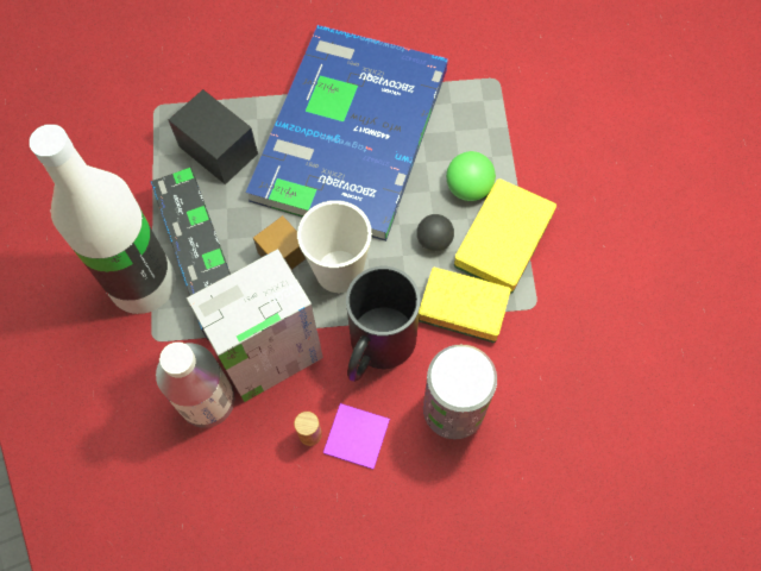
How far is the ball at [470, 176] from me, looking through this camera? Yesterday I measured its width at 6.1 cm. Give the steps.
Real size = 6.1 cm (given)
Edge pixels: (446, 176), (495, 176)
Size in the image = 495 - 446 = 49 px
Focal length ~ 890 px
Distance from the camera = focal length * real size / size in the image = 890 * 6.1 / 49 = 110.8 cm
